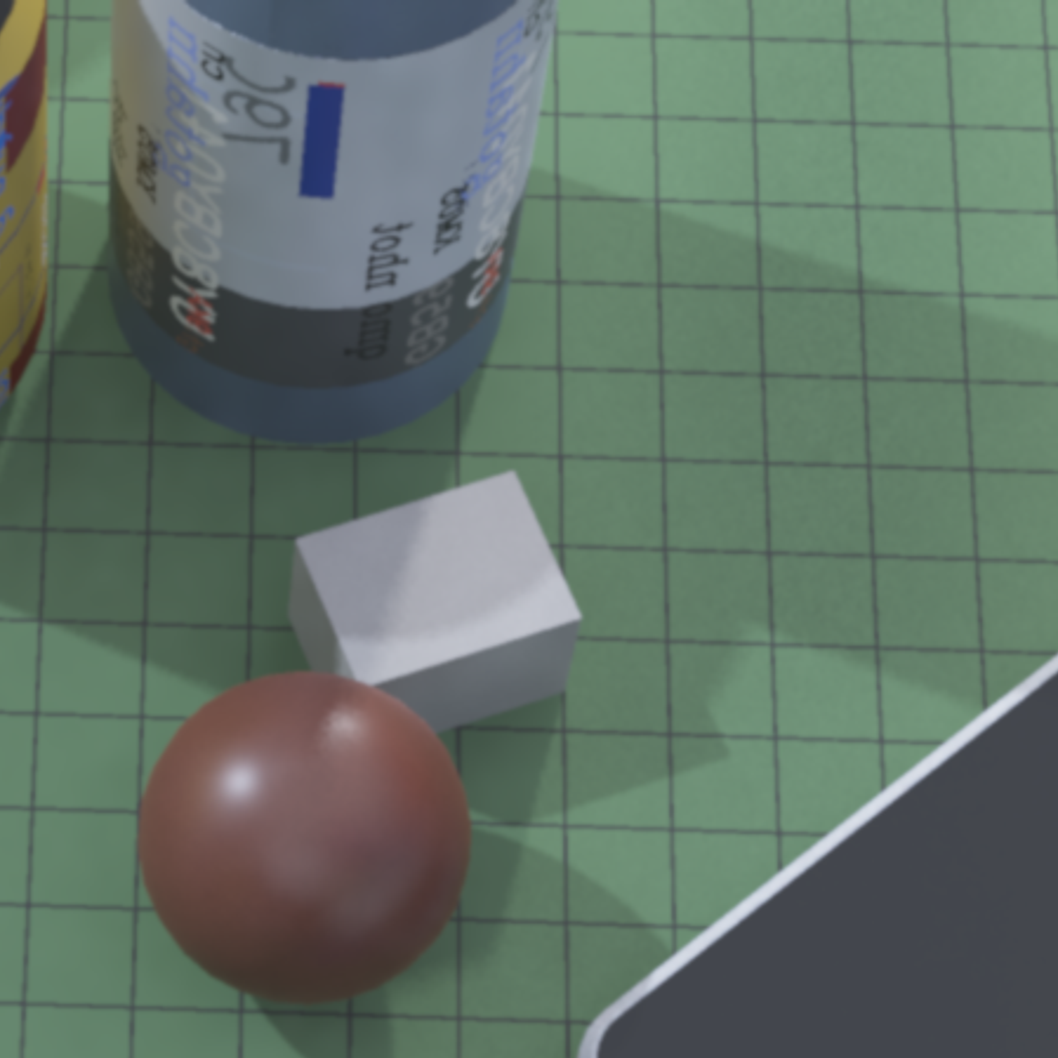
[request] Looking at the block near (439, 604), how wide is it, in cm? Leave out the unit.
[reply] 3.6
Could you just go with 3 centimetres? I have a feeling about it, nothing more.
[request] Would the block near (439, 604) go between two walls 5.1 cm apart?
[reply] Yes
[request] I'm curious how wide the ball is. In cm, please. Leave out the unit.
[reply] 4.2
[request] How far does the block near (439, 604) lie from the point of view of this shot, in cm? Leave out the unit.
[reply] 59
